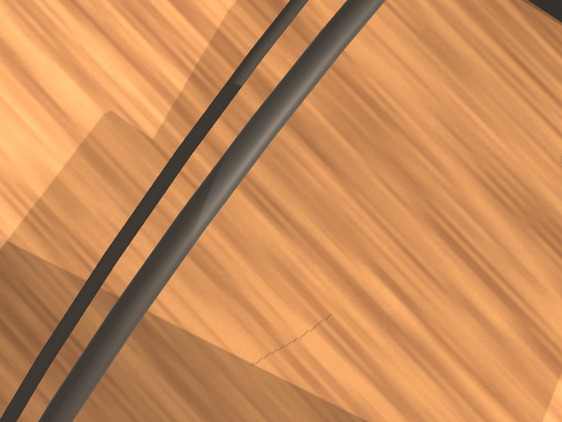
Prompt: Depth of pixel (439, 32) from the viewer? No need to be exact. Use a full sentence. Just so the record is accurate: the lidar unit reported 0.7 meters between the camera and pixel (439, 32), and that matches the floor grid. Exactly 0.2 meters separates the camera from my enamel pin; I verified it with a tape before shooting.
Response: Pixel (439, 32) has a depth from the camera of 0.7 meters.

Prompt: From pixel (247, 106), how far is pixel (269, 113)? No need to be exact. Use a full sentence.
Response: Between pixel (247, 106) and pixel (269, 113), the distance is 0.32 meters.

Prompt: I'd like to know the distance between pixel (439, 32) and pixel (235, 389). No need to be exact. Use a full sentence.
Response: As the crow flies, pixel (439, 32) to pixel (235, 389) is 0.13 meters.

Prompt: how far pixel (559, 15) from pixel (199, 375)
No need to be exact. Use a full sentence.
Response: In the real scene, pixel (559, 15) and pixel (199, 375) are separated by 0.16 meters, point to point.

